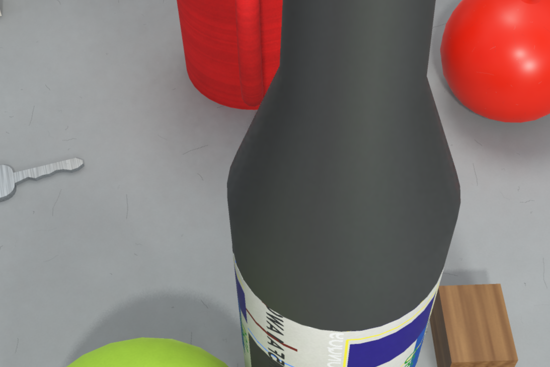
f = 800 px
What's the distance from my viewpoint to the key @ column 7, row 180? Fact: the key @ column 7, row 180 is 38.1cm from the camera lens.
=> 38.1cm
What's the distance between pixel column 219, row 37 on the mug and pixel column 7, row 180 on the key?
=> Around 12.2cm
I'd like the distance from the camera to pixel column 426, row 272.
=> Around 19.6cm
